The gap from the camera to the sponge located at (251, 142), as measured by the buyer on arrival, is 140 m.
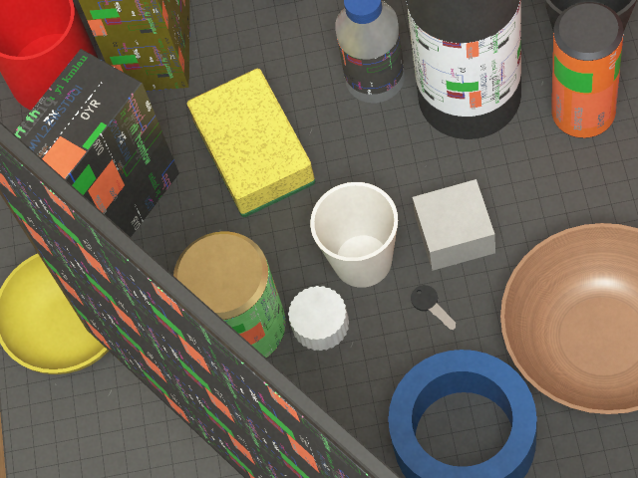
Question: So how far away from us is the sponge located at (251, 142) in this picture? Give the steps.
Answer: 140 m can't be right, so I'll go by the picture.
True size ≈ 7.1 cm
Edges: (213, 161), (289, 123)
Apparent size = sqrt((289 - 213)^2 + (161 - 123)^2) = 85 px
Focal length ≈ 1670 px
Depth = focal length * true size / apparent size = 1670 * 7.1 / 85 = 139.5 cm
